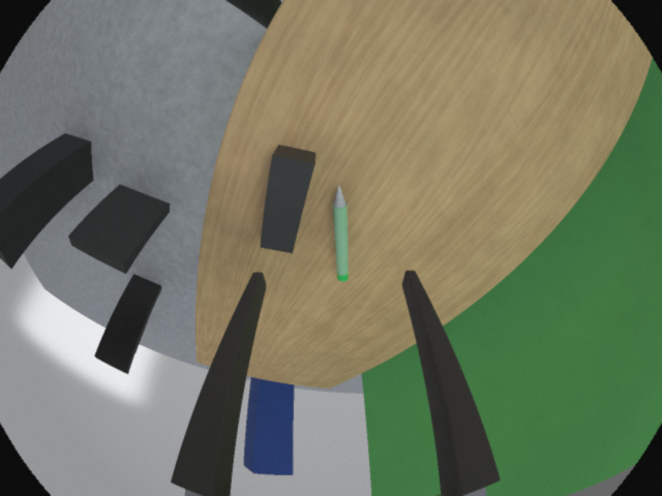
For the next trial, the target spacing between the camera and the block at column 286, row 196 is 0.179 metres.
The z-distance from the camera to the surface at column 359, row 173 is 0.229 metres.
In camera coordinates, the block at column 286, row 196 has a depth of 0.209 metres.
